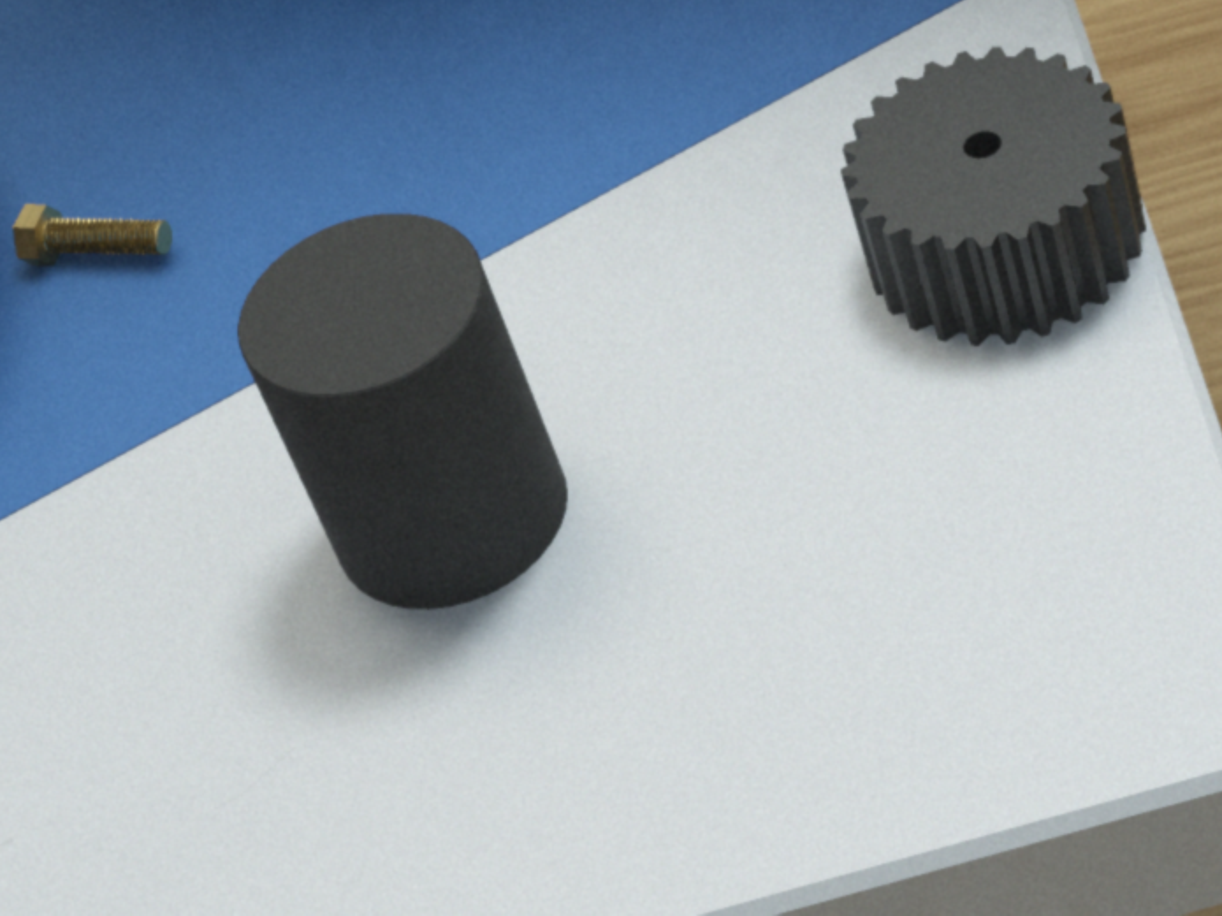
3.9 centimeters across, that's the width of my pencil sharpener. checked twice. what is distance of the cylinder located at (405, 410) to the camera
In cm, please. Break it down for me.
Physical size ≈ 3.6 cm
Edges: (290, 457), (520, 365)
Size in the image = sqrt((520 - 290)^2 + (457 - 365)^2) = 248 px
Focal length ≈ 3690 px
Depth = focal length * physical size / size in the image = 3690 * 3.6 / 248 = 53.6 cm
